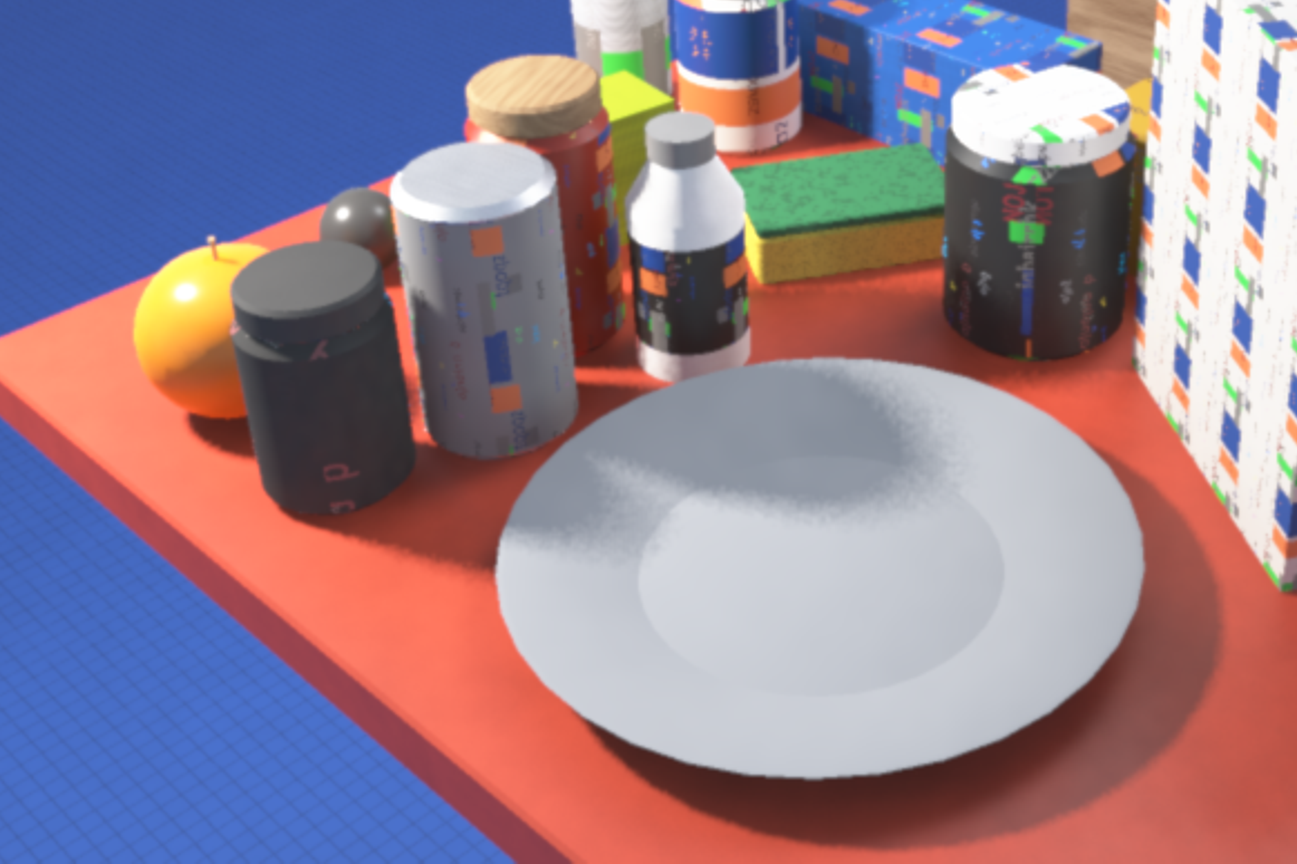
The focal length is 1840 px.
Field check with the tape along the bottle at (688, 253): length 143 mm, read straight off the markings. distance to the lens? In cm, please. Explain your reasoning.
Actual span ≈ 14.3 cm (from the question)
Endpoints: (678, 112), (696, 375)
Span in the image = √((696 − 678)² + (375 − 112)²) = 264 px
Depth = focal length × actual span / span in the image = 1840 × 14.3 / 264 = 99.7 cm
